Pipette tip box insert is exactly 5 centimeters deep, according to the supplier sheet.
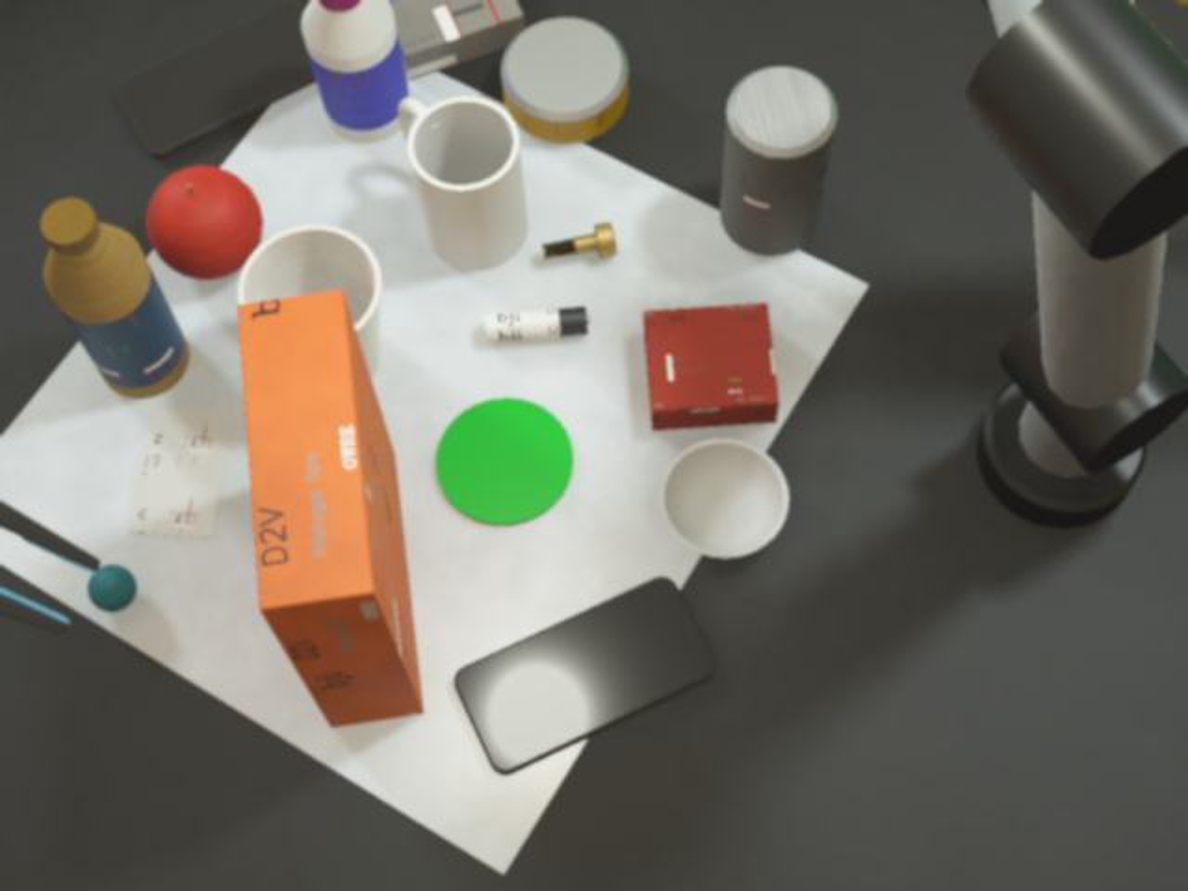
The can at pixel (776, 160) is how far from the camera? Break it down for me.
Physical span ≈ 6.3 cm
Edge pixels: (725, 157), (829, 165)
Span in the image = √((829 − 725)² + (165 − 157)²) = 104 px
Focal length ≈ 1750 px
Depth = focal length × physical span / span in the image = 1750 × 6.3 / 104 = 106.0 cm
